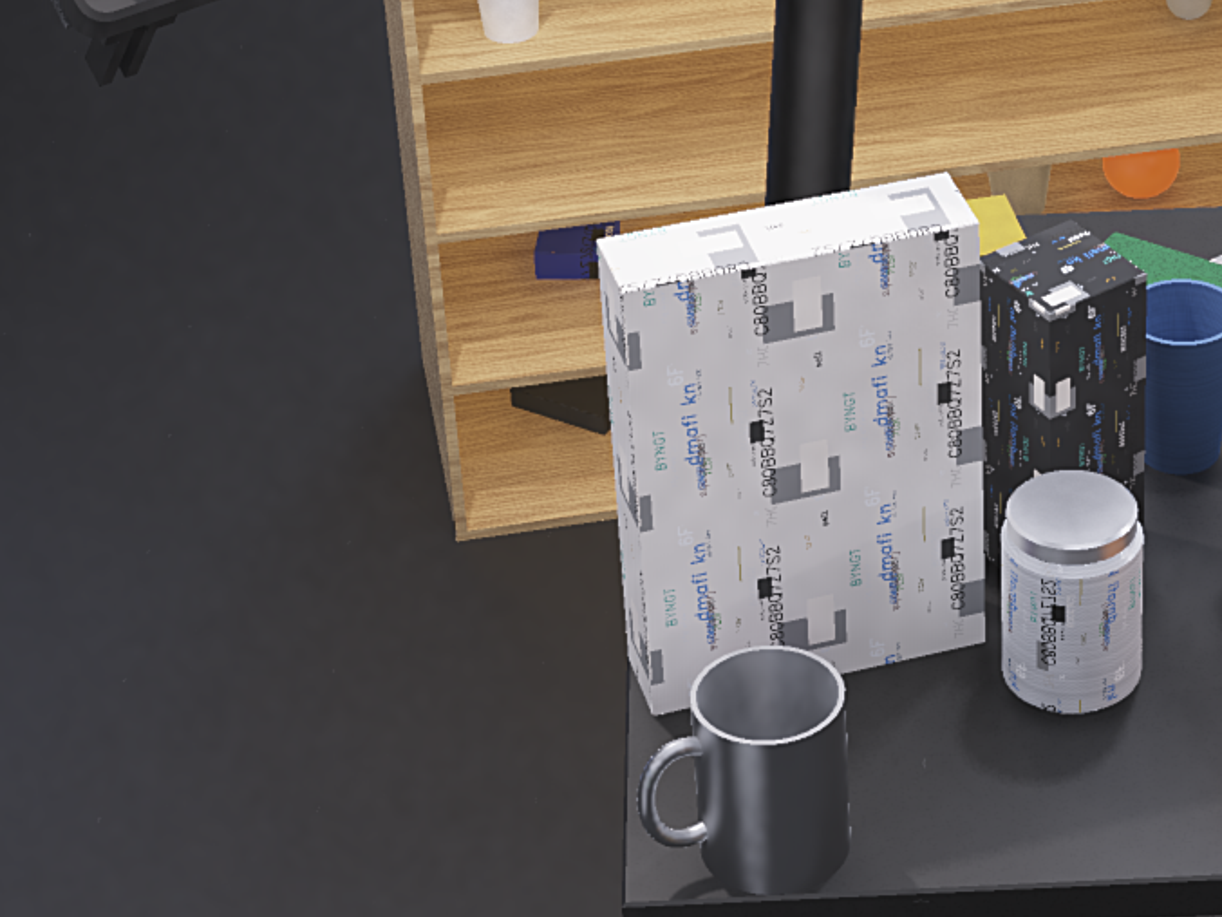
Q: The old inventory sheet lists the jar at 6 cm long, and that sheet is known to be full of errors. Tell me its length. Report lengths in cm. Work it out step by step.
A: Distance ≈ 230.7 cm
Endpoints: (1071, 471), (1071, 713)
Apparent span = 713 − 471 = 242 px
Focal length ≈ 4040 px
True span = distance × apparent span ÷ focal length = 230.7 × 242 ÷ 4040 = 13.8 cm
